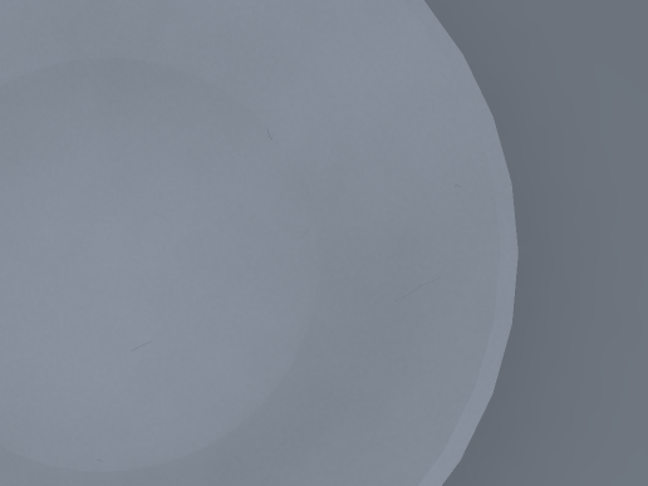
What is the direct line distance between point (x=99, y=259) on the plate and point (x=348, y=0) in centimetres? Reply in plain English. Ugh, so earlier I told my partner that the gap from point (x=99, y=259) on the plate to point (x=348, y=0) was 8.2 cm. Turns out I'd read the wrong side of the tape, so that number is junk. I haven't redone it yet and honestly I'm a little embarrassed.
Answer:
The straight-line distance between point (x=99, y=259) on the plate and point (x=348, y=0) is 6.5 cm.
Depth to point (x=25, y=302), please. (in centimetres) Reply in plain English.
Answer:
Along the camera's viewing axis, point (x=25, y=302) is 22.9 cm out.
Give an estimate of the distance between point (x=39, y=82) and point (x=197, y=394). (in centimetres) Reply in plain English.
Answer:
Straight-line distance, point (x=39, y=82) to point (x=197, y=394): 6.7 cm.
